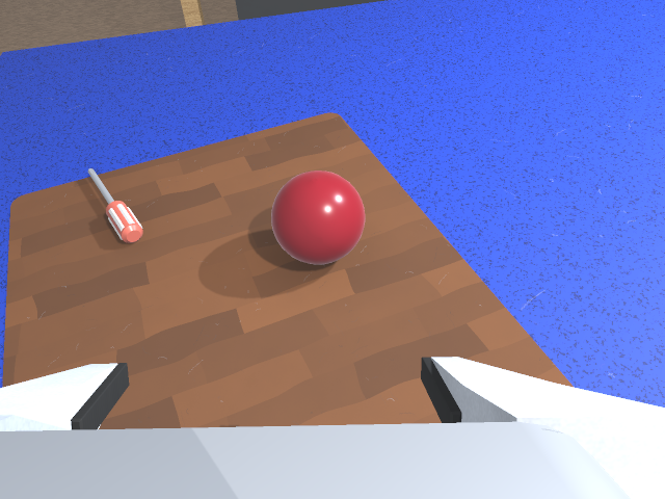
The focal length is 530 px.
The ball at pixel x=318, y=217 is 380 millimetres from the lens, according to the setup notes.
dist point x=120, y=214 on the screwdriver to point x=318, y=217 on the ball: 192 millimetres
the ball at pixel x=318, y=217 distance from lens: 380 millimetres
